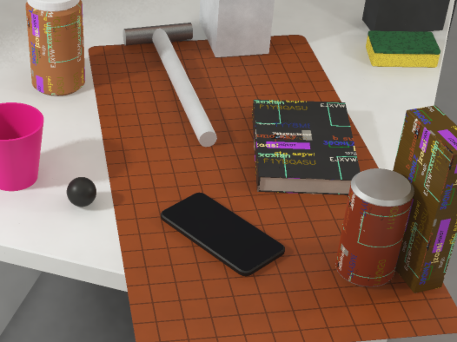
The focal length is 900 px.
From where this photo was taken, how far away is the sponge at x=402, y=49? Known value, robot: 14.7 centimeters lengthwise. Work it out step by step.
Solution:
Actual size = 14.7 cm, as given
Endpoints: (367, 49), (440, 49)
Size in pixels = 440 - 367 = 73 px
Depth = focal length * actual size / size in pixels = 900 * 14.7 / 73 = 181.2 cm
